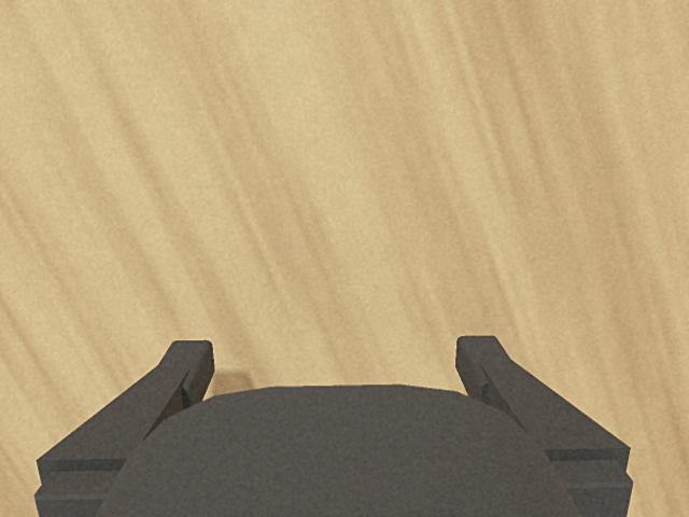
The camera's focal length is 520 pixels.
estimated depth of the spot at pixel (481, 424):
6.6 cm
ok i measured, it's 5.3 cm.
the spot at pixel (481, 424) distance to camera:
5.3 cm
